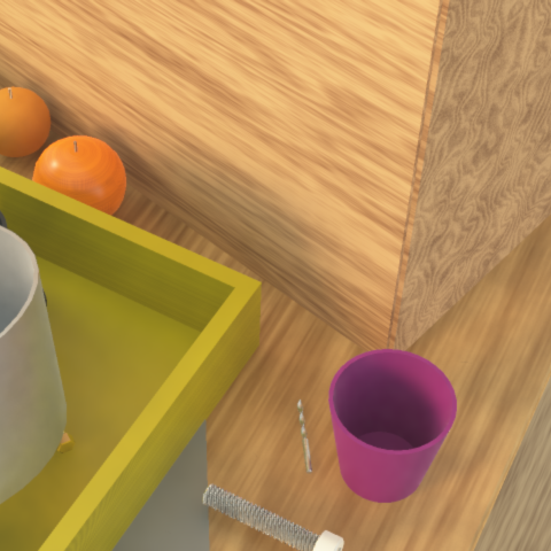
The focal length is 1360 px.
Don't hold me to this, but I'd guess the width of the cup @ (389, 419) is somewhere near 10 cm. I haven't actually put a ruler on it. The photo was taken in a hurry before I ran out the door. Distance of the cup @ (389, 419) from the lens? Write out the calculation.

True span ≈ 8.1 cm
Edges: (334, 434), (455, 414)
Span in pixels = √((455 - 334)² + (434 - 414)²) = 123 px
Distance from the camera = focal length · true span / span in pixels = 1360 · 8.1 / 123 = 89.6 cm
